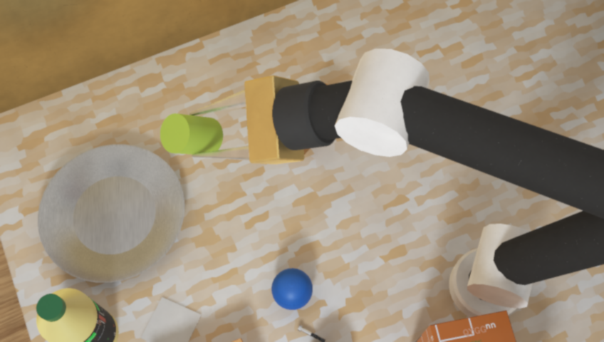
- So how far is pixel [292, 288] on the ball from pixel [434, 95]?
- 37.1 cm
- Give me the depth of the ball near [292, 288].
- 94.4 cm
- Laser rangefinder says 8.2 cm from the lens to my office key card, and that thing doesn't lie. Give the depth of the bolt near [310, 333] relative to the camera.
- 97 cm
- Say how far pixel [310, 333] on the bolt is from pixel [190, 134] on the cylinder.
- 33.1 cm
